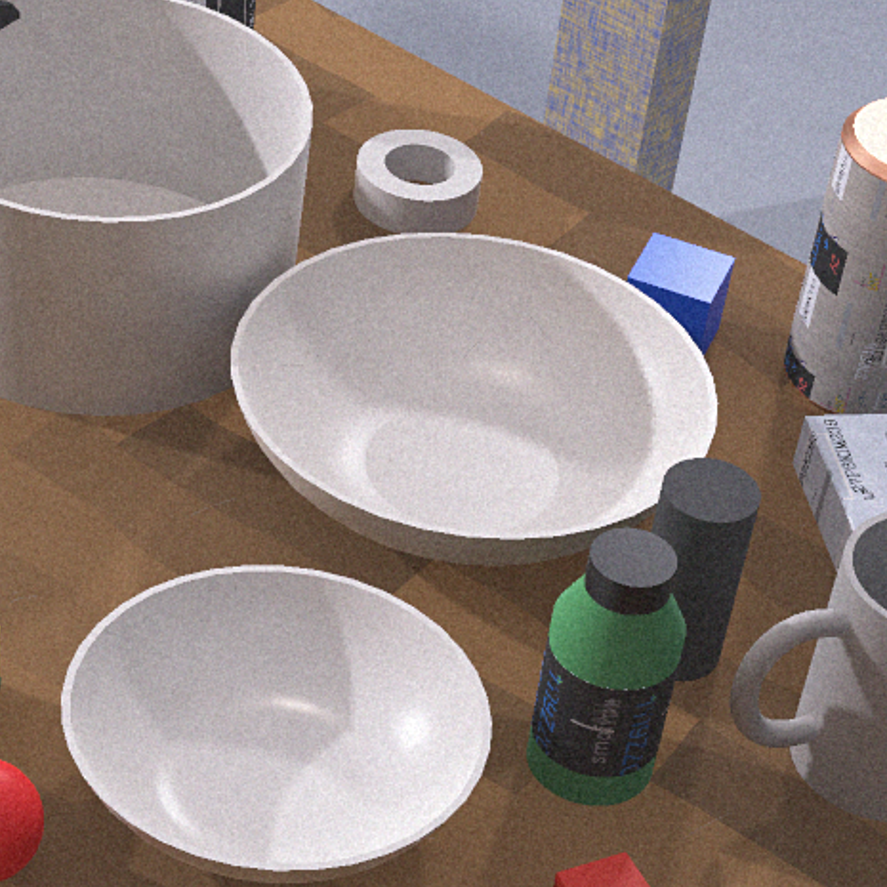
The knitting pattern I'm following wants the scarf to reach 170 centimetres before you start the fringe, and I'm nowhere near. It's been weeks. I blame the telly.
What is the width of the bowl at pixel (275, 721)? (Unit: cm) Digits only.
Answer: 15
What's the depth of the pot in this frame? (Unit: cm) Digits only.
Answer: 116
